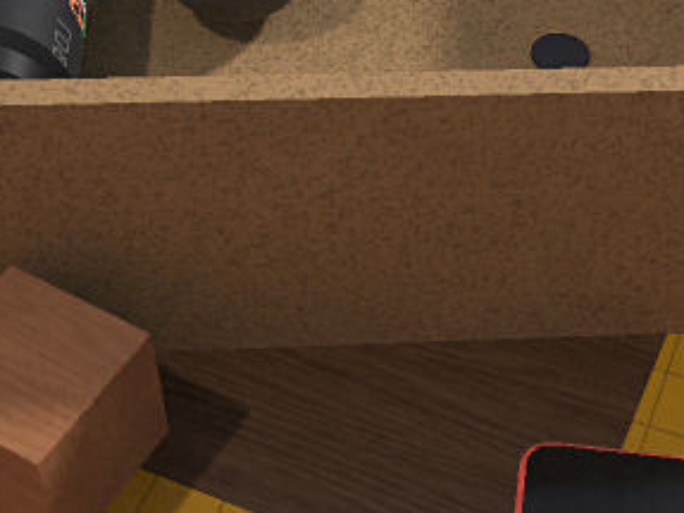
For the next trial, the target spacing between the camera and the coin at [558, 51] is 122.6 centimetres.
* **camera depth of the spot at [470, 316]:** 52.6 centimetres
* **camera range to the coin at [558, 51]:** 62.4 centimetres
